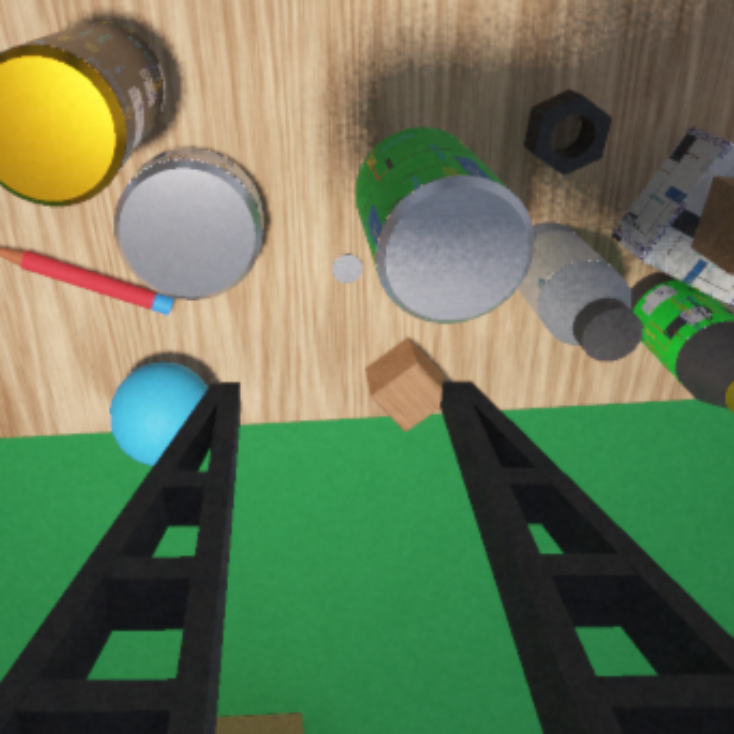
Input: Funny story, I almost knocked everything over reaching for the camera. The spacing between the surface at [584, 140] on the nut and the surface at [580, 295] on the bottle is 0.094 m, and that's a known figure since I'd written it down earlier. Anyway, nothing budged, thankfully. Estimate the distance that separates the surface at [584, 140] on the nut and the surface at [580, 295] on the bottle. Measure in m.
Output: 0.094 m
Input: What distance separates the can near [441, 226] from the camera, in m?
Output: 0.308 m
